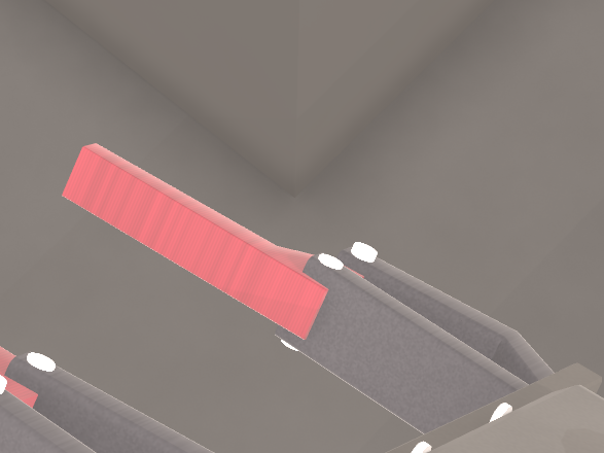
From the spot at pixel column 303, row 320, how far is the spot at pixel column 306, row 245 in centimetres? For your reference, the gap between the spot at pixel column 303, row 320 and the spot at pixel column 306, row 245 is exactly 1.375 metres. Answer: 137.5 centimetres.
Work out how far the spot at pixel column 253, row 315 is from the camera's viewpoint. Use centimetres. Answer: 213.3 centimetres.
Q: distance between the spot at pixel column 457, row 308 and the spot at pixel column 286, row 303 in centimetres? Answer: 3.7 centimetres.
